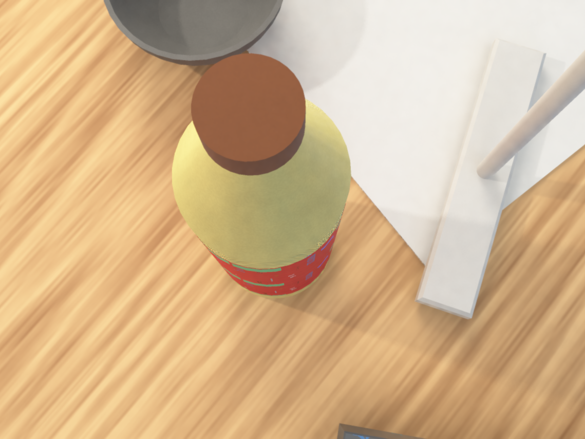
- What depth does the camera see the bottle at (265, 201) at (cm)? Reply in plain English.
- Somewhere near 19.7cm.
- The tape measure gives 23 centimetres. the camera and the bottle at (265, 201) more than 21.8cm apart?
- Yes
